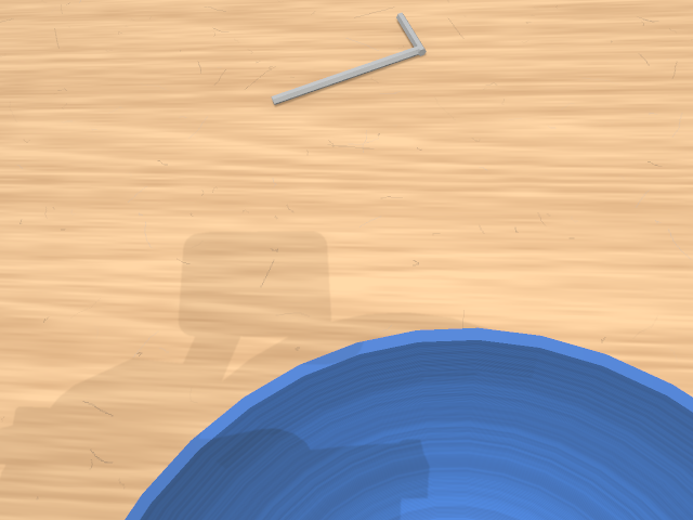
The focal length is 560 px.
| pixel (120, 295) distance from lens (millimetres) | 219 |
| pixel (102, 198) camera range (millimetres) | 243 |
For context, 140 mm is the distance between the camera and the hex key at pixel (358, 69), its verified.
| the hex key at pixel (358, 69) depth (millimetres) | 140 |
